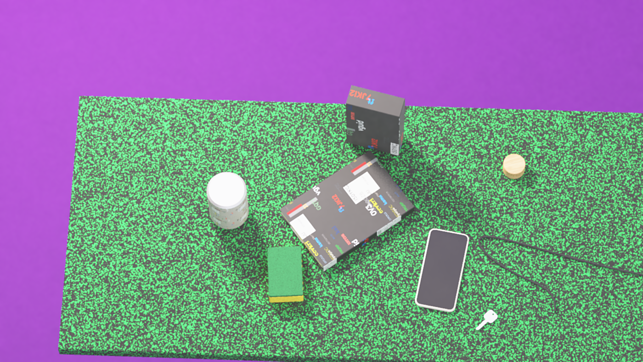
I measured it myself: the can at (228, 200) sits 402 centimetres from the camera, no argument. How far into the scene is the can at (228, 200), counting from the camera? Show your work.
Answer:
Depth ≈ 402.0 cm (given)
There's nothing to calculate: the depth is 402.0 cm.
